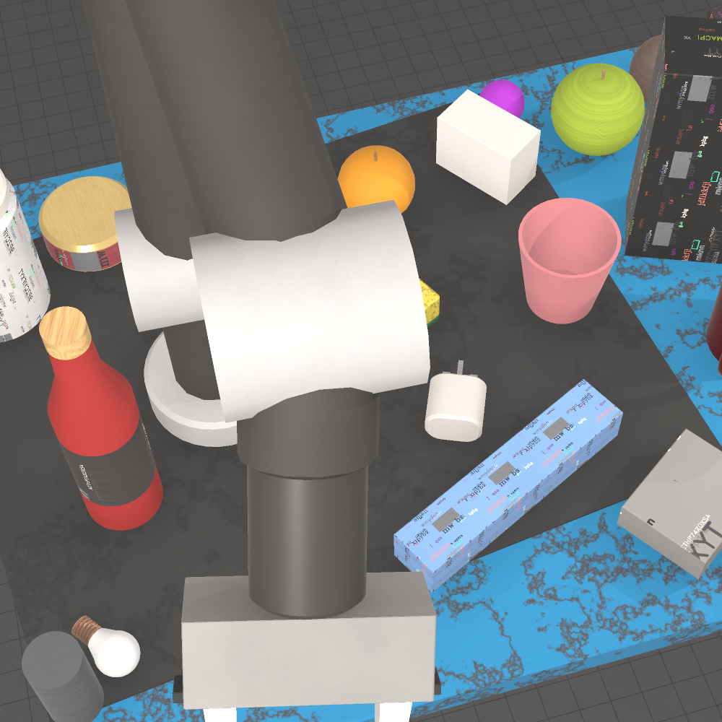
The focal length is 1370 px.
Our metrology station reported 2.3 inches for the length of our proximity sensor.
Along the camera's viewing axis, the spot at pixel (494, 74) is 91.7 inches out.
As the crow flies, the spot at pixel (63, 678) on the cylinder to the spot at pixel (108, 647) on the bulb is 2.5 inches.
